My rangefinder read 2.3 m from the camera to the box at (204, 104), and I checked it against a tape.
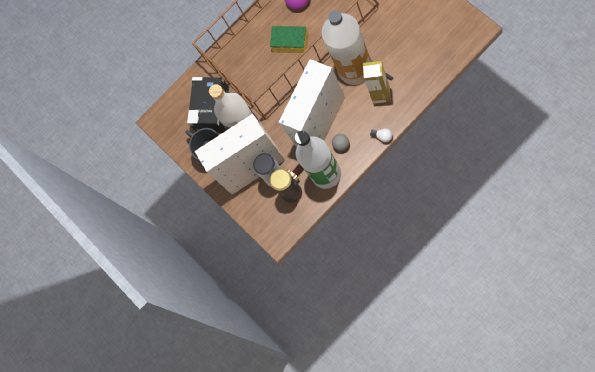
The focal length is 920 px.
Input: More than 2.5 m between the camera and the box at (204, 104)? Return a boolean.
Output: false
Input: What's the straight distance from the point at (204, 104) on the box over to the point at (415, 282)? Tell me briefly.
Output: Straight line: 1 m.
